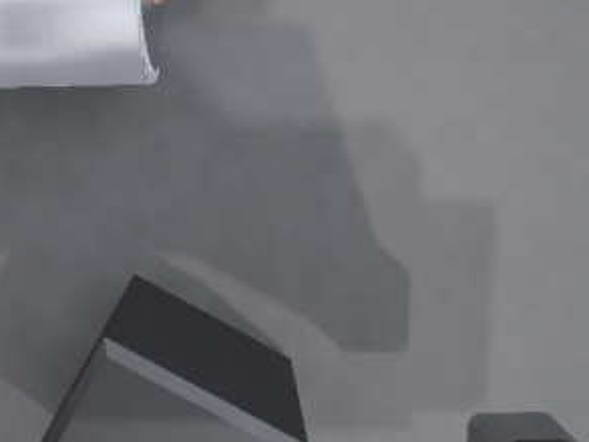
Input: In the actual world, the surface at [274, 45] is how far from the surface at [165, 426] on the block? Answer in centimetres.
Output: Approximately 5.9 cm.
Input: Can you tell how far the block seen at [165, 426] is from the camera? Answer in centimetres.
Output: Estimated at 8.7 cm.
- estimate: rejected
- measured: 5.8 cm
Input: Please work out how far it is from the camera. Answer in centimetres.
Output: 5.8 cm from the camera.
